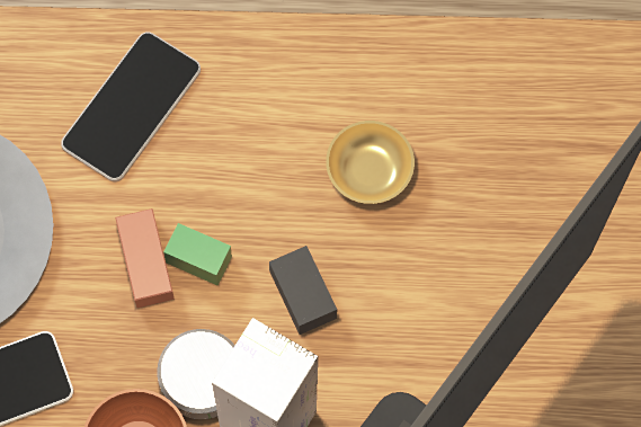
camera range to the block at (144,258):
6.3 feet.
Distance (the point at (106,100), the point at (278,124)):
0.6 feet.
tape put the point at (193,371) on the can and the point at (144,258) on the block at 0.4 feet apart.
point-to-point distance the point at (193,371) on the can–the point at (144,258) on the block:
0.4 feet.
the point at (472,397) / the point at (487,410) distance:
0.9 feet.
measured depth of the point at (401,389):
6 feet.
